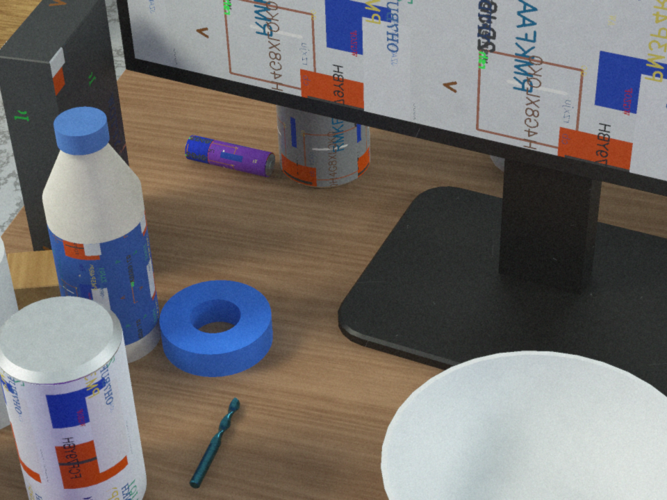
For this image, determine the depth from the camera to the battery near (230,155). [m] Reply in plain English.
Somewhere near 1.04 metres.

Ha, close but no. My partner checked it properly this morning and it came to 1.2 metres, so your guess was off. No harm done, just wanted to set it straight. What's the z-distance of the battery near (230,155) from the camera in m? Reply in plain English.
The depth is 1.2 metres.

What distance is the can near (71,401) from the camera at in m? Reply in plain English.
0.833 metres.

